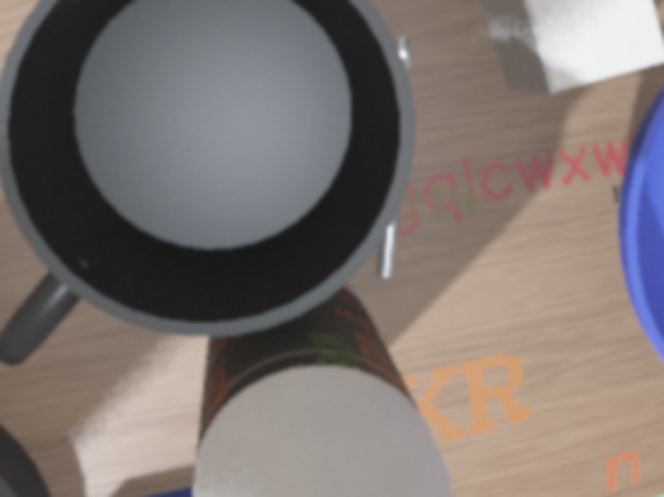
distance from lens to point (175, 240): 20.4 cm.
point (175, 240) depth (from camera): 20.4 cm.
